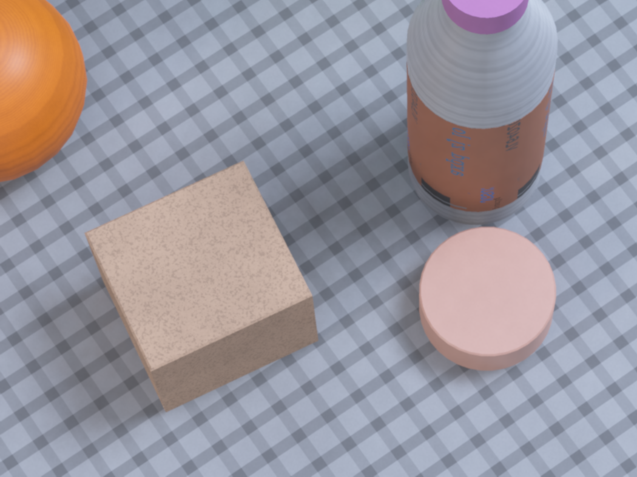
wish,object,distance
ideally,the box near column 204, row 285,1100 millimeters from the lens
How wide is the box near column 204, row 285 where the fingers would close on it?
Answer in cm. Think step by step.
Distance ≈ 85.9 cm
Endpoints: (123, 323), (287, 246)
Span in pixels = sqrt((287 - 123)^2 + (323 - 246)^2) = 181 px
Focal length ≈ 2330 px
True span = distance * span in pixels / focal length = 85.9 * 181 / 2330 = 6.7 cm
